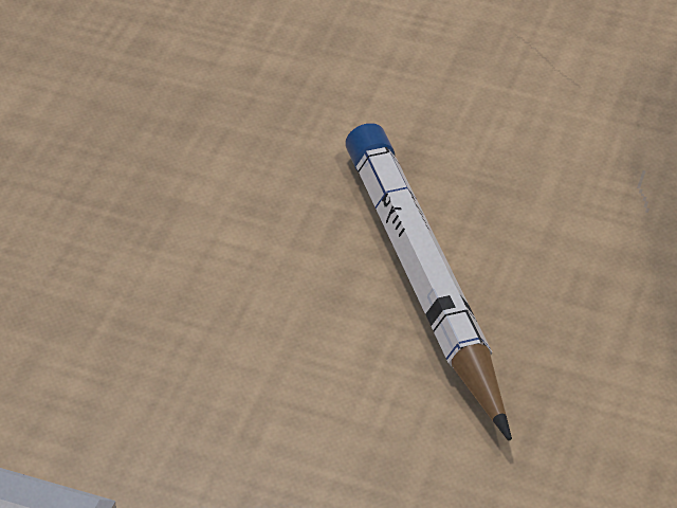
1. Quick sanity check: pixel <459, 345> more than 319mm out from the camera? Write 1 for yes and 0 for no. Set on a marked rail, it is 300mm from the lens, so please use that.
0
